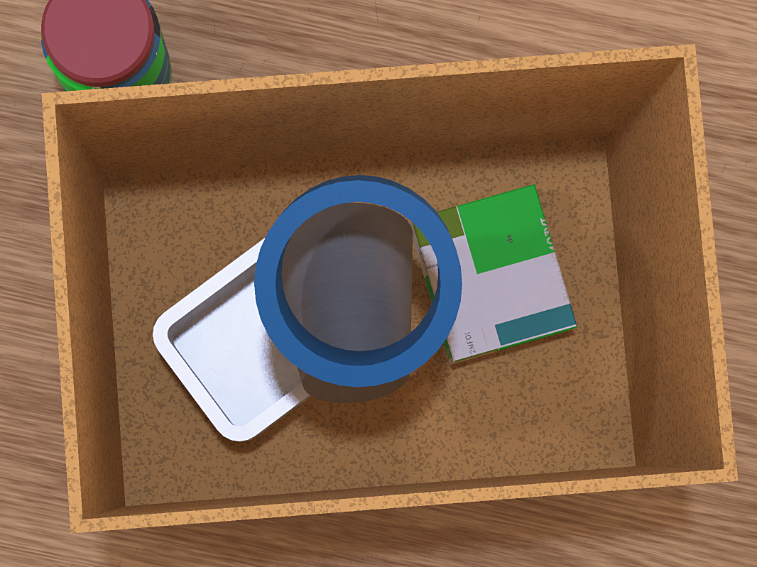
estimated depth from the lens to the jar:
96.1 cm
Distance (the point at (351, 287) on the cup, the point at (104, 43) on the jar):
18 cm
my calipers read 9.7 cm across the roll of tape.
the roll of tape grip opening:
9.7 cm
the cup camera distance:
93 cm
